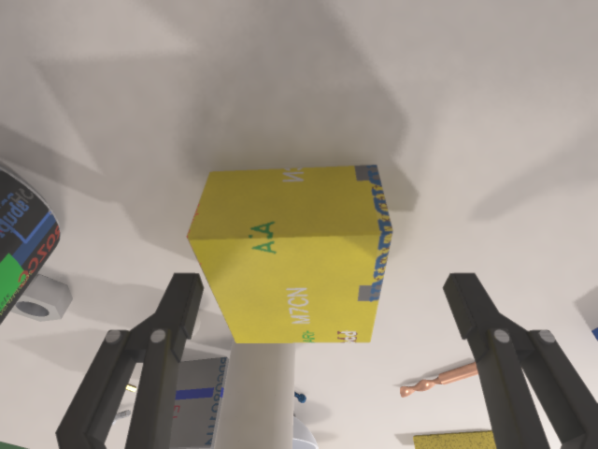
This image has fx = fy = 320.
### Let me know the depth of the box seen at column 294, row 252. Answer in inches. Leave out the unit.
4.1

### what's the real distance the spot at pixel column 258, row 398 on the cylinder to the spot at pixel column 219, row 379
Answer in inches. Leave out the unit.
2.5

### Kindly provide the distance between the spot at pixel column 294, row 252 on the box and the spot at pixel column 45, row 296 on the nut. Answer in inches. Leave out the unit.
6.1

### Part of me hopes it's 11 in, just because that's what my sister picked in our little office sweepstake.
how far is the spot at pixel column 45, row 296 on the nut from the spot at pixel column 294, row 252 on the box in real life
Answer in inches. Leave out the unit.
6.1

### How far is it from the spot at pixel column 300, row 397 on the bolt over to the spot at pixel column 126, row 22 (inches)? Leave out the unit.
12.1

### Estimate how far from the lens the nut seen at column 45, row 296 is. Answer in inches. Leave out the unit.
6.9

